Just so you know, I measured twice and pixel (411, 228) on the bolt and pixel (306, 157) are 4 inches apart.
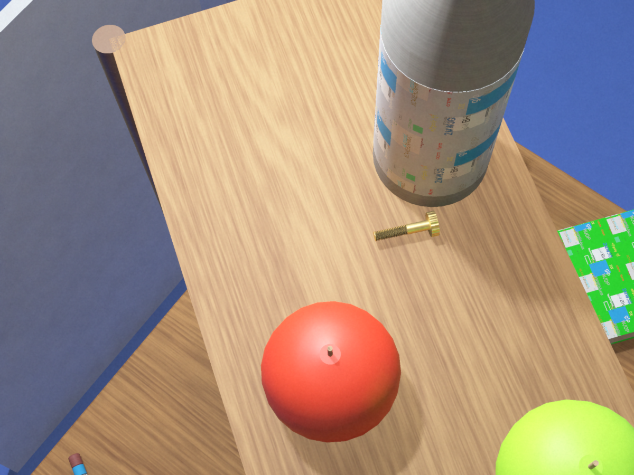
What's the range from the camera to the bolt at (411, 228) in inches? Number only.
28.7
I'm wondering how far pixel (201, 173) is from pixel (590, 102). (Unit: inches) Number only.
95.9
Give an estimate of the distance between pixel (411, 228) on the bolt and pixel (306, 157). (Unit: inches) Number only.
4
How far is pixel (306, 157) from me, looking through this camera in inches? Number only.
30.2
